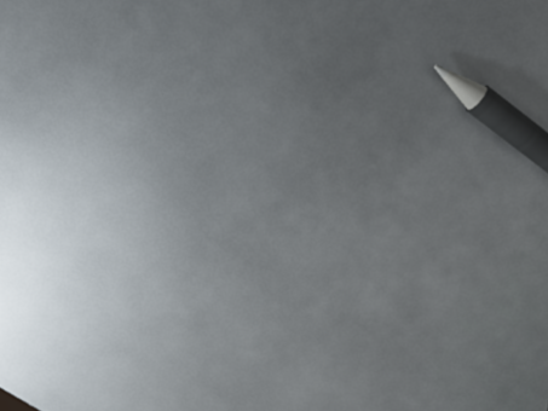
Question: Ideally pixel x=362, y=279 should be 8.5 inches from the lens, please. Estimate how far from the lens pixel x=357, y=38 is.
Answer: Pixel x=357, y=38 sits 7.4 inches from the camera.

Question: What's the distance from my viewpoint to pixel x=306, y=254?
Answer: The distance from the camera to pixel x=306, y=254 is 8.2 inches.

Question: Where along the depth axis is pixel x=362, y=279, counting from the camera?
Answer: Pixel x=362, y=279 sits 8.3 inches from the camera.

